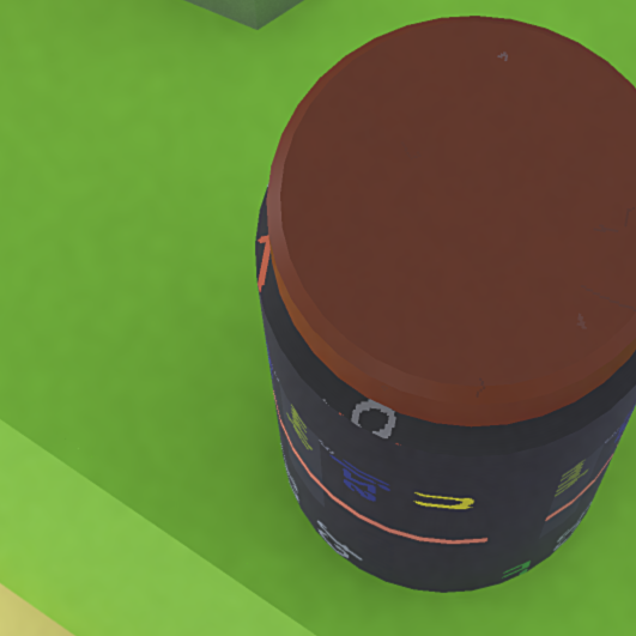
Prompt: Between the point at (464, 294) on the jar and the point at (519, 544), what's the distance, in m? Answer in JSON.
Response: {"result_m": 0.092}

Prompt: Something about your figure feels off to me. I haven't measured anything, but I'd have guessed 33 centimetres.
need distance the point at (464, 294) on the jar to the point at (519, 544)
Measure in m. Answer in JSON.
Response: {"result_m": 0.092}

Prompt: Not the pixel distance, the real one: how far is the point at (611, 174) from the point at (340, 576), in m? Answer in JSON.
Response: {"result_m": 0.137}

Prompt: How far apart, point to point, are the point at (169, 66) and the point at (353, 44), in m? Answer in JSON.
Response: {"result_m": 0.039}

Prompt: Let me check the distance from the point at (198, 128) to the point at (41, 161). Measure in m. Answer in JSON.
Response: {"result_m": 0.033}

